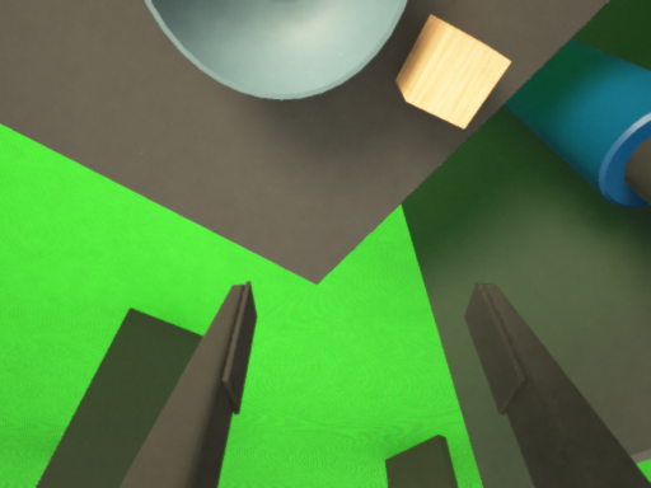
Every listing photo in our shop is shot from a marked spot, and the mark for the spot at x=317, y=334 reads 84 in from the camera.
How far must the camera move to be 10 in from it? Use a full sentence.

That would be 74 in.

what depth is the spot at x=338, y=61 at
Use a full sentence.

The spot at x=338, y=61 has a depth from the camera of 11.1 in.

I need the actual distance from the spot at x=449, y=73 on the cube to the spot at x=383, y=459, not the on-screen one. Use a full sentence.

Taking depth into account, the spot at x=449, y=73 on the cube and the spot at x=383, y=459 are 143.4 in apart.

